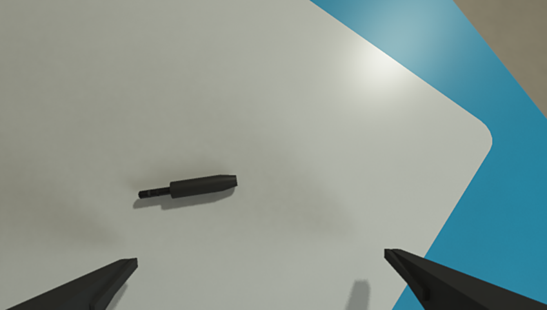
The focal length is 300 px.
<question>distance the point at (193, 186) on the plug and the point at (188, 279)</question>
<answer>Approximately 39 millimeters.</answer>
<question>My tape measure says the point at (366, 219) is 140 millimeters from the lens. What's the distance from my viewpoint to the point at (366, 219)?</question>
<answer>140 millimeters.</answer>
